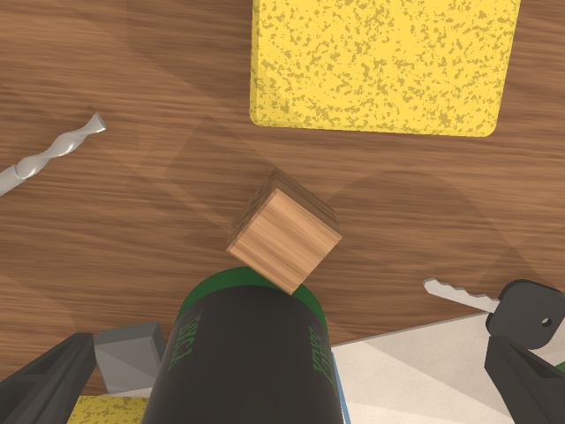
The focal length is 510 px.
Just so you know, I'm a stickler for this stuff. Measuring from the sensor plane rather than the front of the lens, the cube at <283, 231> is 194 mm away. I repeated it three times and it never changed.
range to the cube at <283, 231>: 194 mm
